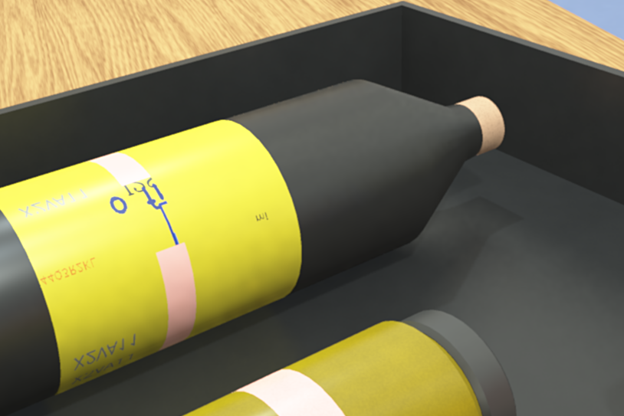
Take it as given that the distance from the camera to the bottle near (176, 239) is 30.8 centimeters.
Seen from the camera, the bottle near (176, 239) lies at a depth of 30.8 centimeters.
